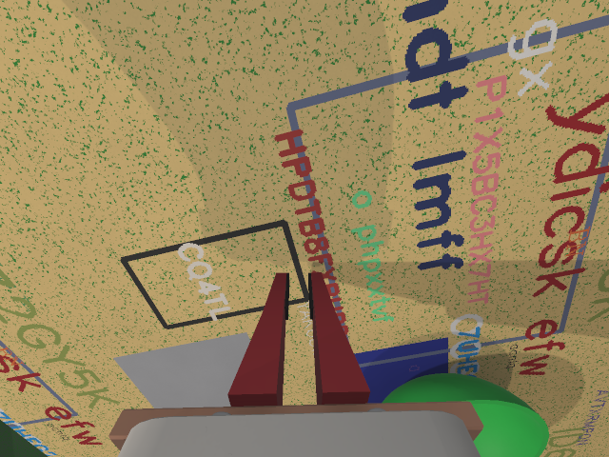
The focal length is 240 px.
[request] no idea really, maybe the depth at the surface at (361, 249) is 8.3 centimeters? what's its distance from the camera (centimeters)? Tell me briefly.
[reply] The camera is 11.9 centimeters from the surface at (361, 249).
